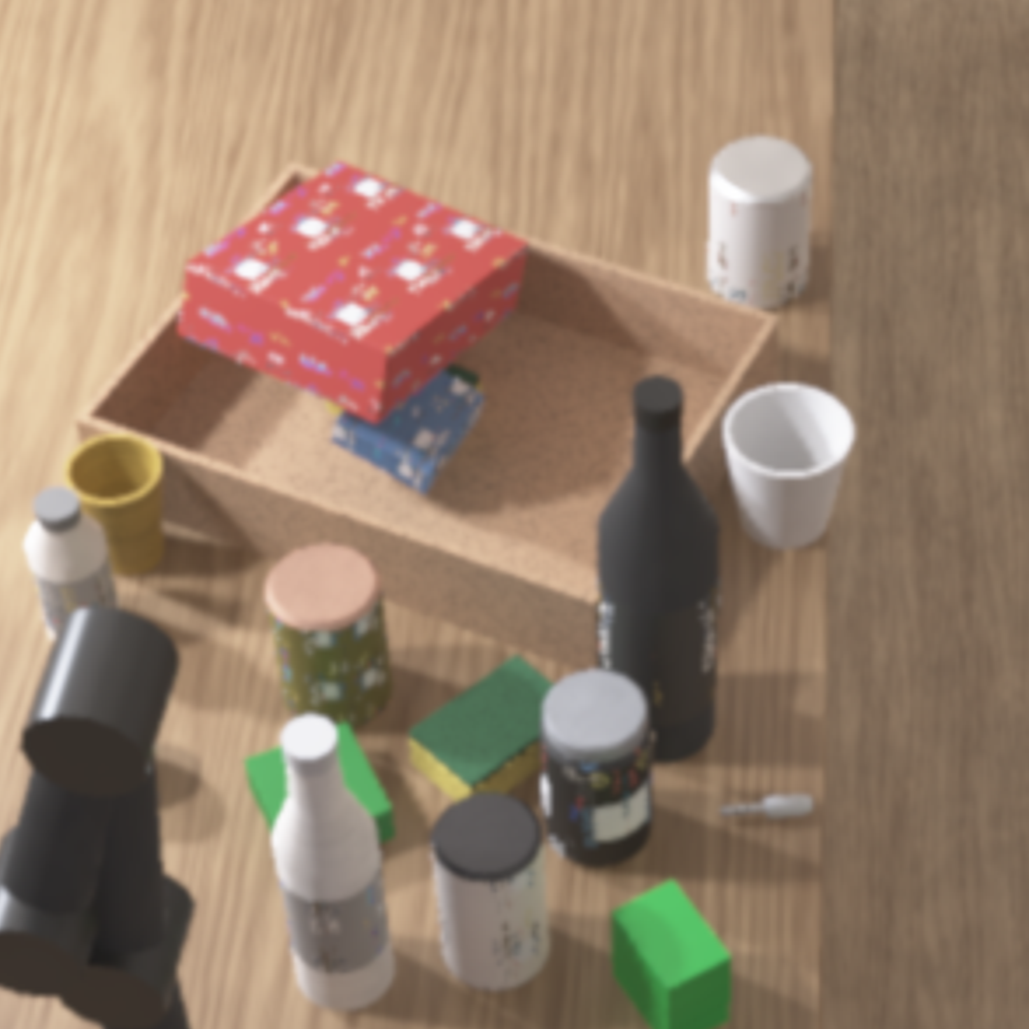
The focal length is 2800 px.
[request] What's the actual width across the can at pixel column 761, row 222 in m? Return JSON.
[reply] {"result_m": 0.07}
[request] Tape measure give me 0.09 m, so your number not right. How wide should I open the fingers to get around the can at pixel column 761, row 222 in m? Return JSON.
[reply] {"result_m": 0.09}
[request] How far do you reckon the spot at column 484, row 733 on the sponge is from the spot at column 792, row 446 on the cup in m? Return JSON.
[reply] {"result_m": 0.43}
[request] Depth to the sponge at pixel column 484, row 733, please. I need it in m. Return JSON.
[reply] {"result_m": 2.36}
